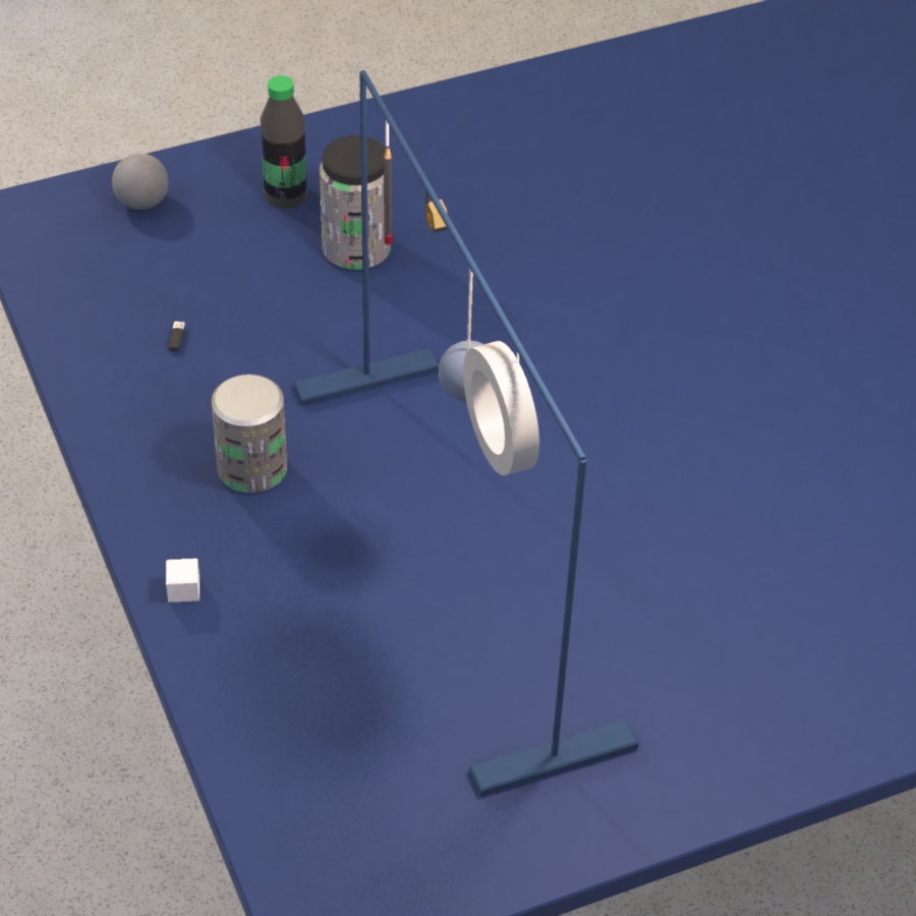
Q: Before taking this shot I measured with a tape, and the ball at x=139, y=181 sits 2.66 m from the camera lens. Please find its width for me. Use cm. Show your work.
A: Distance ~ 266.0 cm, as given
Opposite edges: (112, 181), (167, 181)
Span in the image = 167 - 112 = 55 px
Focal length ~ 2120 px
Real span = distance * span in the image / focal length = 266.0 * 55 / 2120 = 6.9 cm
